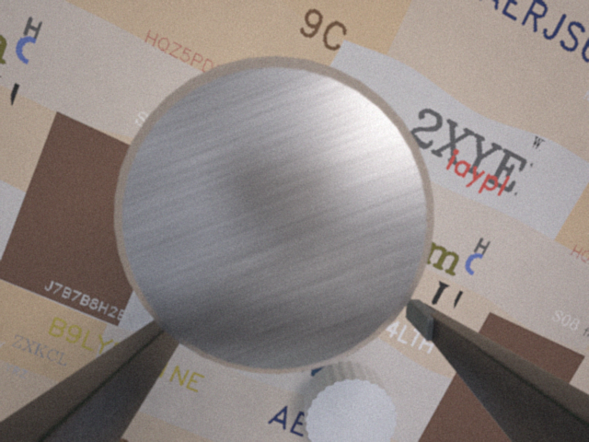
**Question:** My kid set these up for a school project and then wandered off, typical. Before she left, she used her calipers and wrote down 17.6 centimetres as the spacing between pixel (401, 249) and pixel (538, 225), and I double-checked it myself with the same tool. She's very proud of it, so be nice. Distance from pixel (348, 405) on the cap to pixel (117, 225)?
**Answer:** 16.9 centimetres

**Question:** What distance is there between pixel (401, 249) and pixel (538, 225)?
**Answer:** Straight line: 17.6 centimetres.

